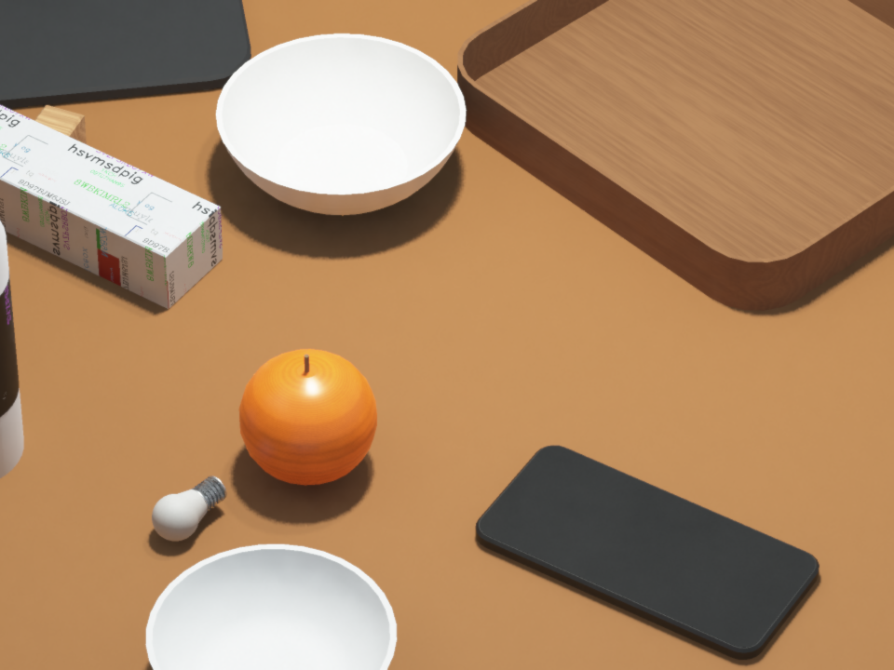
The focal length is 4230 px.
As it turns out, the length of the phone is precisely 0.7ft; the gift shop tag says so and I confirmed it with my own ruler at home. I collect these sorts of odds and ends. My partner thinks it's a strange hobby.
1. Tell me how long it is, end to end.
It's 0.7ft long.
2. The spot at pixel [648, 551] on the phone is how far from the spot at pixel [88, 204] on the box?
1.6ft
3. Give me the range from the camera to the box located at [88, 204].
9.7ft.
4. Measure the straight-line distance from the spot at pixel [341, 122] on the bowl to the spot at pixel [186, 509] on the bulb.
I get 1.4ft.
